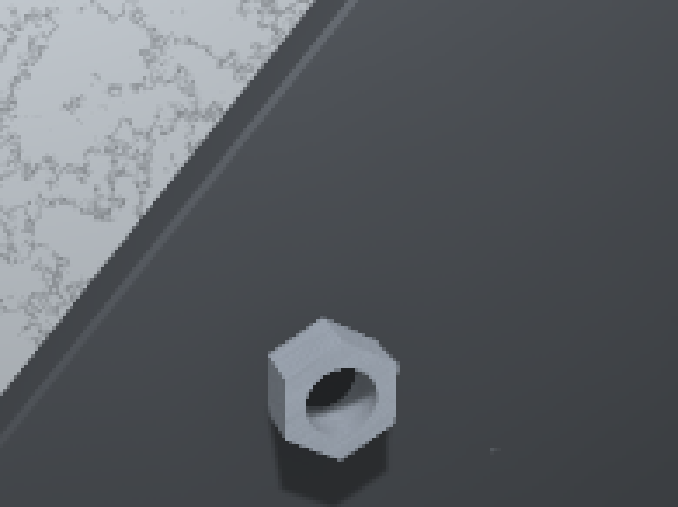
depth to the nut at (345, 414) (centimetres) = 37.8
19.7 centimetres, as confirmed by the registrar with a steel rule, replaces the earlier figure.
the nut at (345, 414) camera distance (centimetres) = 19.7
